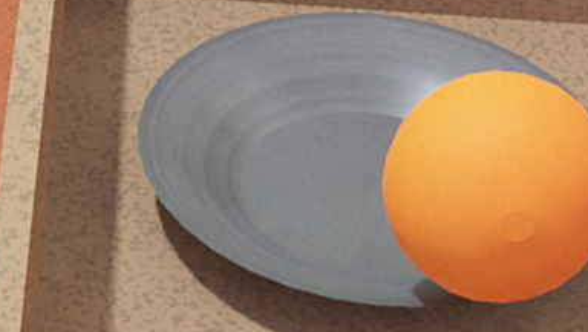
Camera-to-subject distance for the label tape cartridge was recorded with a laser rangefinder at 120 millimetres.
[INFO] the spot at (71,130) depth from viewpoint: 697 millimetres
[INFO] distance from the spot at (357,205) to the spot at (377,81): 57 millimetres
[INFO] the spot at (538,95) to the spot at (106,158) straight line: 151 millimetres
